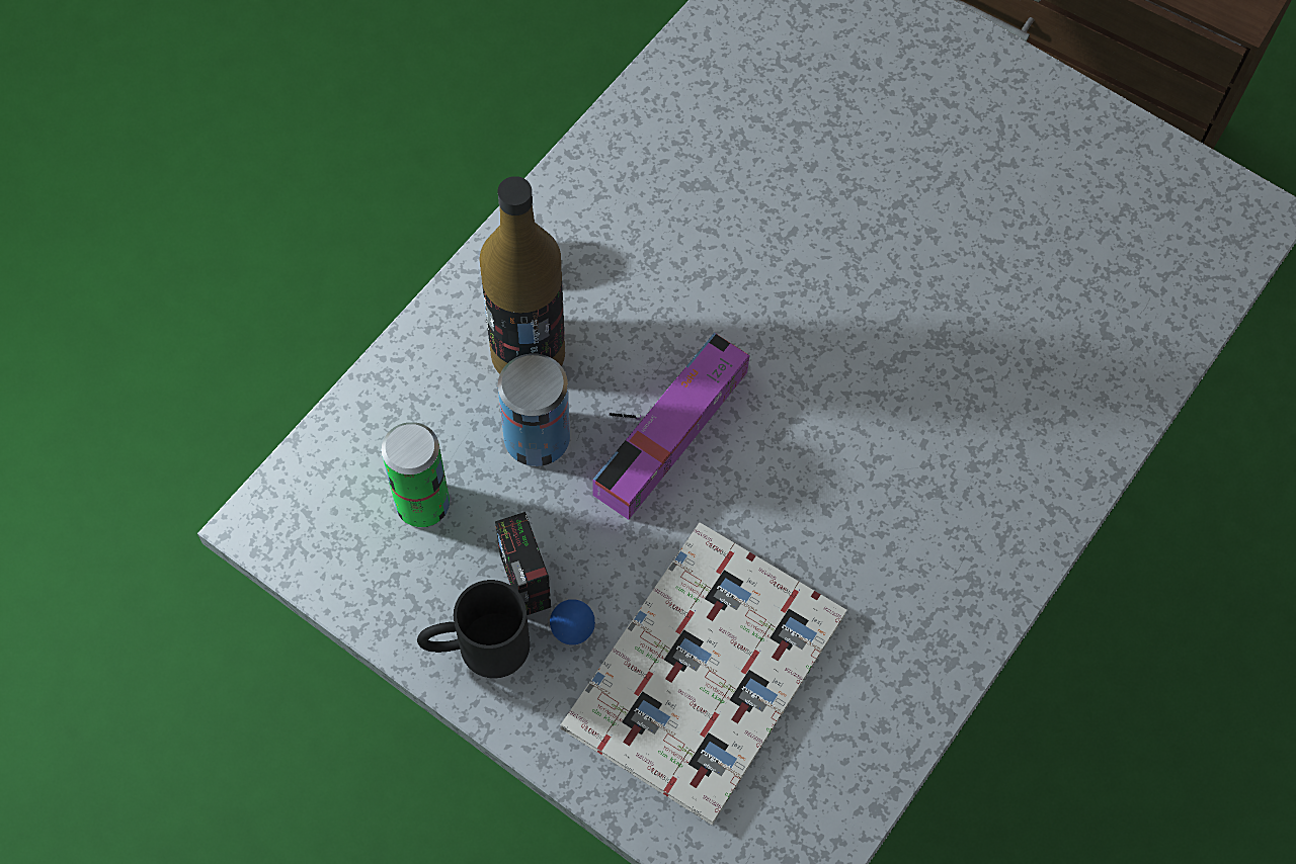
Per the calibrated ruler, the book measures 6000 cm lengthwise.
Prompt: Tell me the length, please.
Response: That 6000 cm doesn't fit this picture. I'd estimate 24 cm.

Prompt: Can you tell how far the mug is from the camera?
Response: That's 178 cm.

